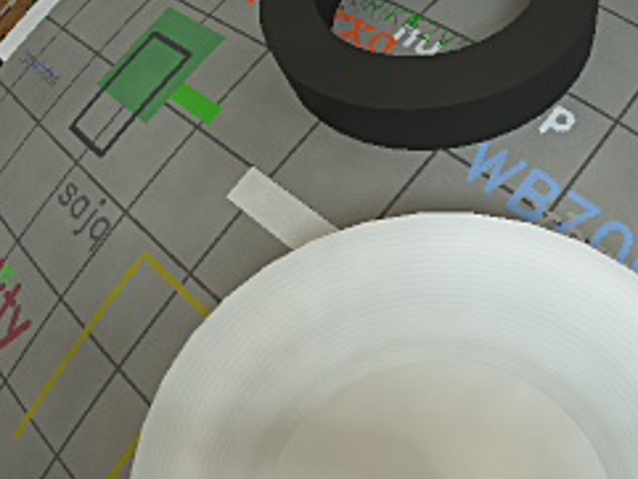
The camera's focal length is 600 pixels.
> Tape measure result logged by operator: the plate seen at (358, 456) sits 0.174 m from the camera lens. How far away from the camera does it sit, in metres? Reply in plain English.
0.174 m from the camera.
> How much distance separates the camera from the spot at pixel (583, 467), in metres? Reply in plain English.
0.152 m from the camera.
